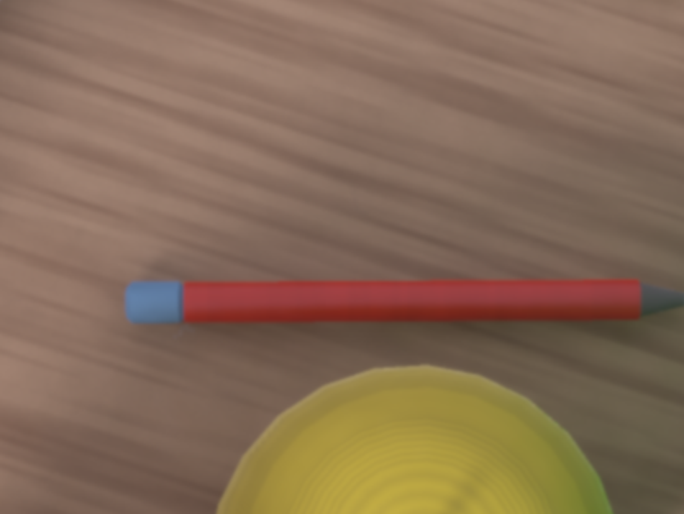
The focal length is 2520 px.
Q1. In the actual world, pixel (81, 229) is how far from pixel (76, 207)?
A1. My estimate is 0.4 cm.

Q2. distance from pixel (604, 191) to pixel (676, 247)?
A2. 1.7 cm or so.

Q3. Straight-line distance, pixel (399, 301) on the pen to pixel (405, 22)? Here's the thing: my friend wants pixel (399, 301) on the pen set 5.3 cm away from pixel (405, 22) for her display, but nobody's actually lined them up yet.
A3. That's roughly 5.7 cm.

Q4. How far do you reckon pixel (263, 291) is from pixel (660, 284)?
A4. About 7.5 cm.

